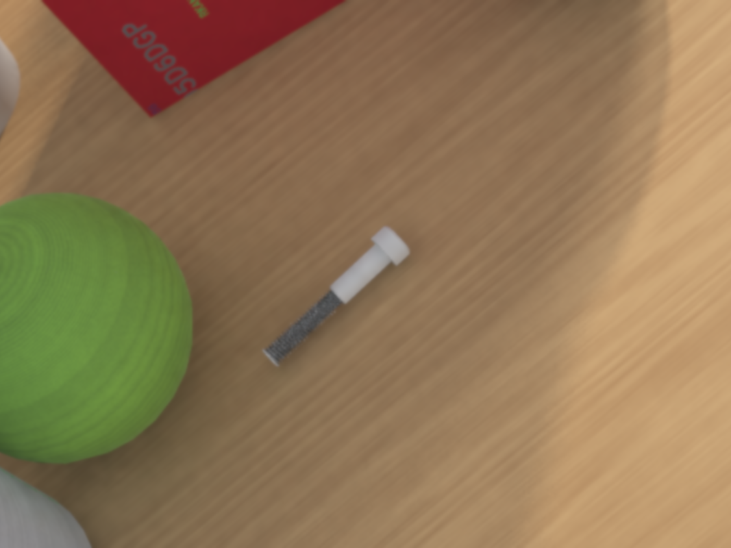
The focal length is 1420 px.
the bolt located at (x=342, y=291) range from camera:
0.354 metres
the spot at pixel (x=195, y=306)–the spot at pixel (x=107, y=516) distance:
0.06 metres
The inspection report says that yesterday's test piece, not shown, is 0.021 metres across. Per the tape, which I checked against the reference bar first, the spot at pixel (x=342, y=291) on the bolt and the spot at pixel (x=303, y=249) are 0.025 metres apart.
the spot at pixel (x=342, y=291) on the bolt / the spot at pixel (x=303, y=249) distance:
0.025 metres
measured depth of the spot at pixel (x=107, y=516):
0.356 metres
